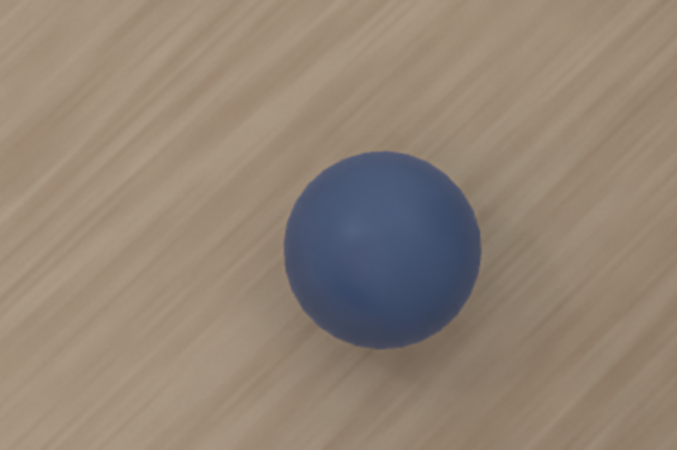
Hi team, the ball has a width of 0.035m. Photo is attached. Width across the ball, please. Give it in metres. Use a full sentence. The physical width of the ball comes out to 0.035m.
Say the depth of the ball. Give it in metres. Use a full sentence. The range from the camera to the ball is 0.336m.
